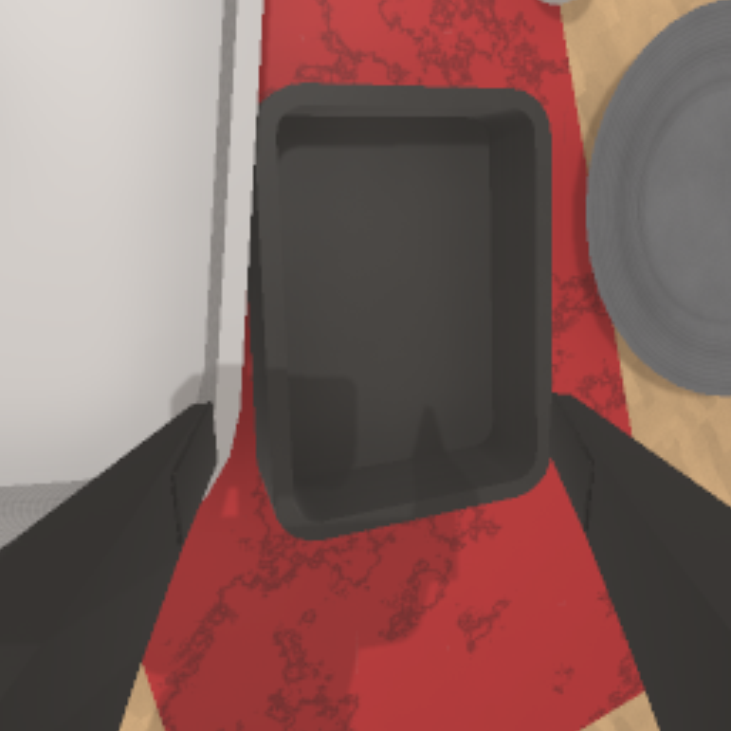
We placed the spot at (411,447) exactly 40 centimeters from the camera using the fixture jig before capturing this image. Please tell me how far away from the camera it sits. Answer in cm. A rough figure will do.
40 centimeters.

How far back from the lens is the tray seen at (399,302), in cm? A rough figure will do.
37 centimeters.

